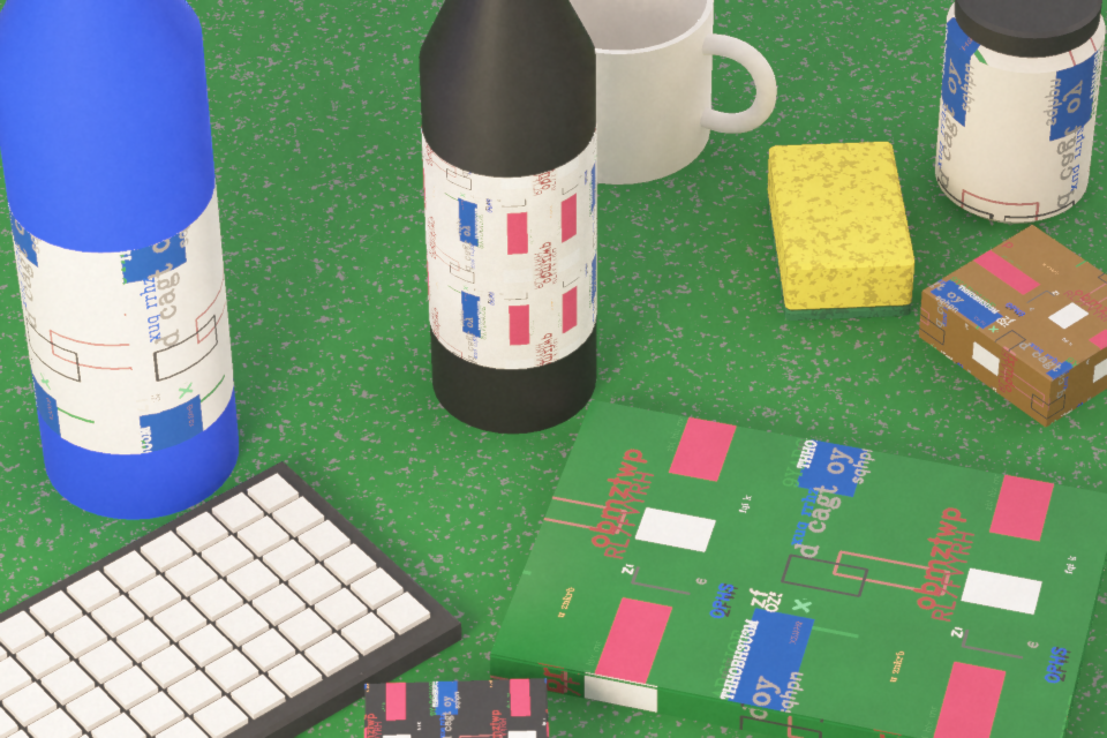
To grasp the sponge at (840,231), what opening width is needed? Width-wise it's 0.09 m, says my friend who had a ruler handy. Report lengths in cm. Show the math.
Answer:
Physical span ≈ 9.0 cm, as given
There's nothing to calculate: the width is 9.0 cm.
